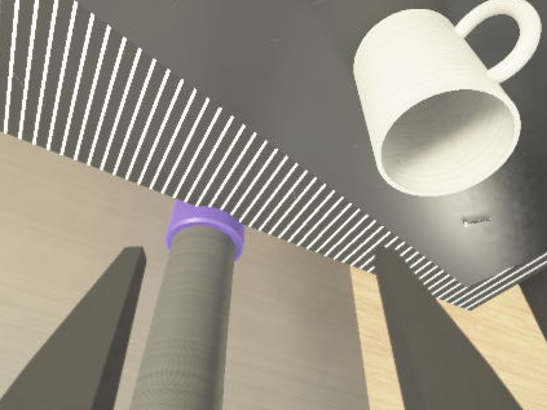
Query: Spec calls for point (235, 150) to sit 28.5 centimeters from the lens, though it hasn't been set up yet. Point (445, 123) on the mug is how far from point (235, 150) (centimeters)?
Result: 18.6
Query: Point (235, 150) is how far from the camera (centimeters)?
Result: 39.2
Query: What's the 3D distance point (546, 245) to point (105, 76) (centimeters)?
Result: 50.3
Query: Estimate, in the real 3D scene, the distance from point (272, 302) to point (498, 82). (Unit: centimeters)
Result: 58.2
